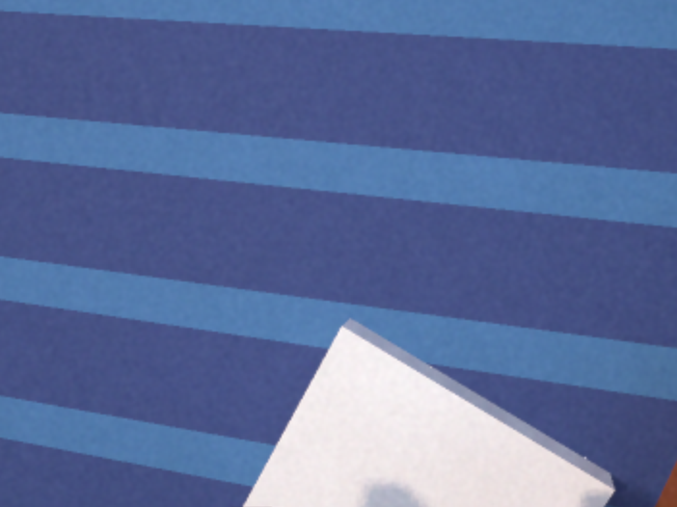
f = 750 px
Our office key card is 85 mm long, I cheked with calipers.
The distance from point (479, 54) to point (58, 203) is 98 mm.
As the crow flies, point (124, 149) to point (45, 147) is 20 mm.
